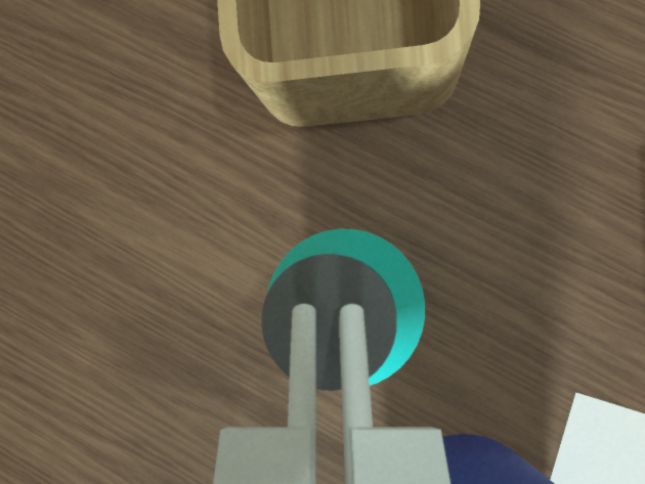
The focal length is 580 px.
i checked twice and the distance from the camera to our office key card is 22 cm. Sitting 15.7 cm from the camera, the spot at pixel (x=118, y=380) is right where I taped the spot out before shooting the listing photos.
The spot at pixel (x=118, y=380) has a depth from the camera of 15.7 cm.
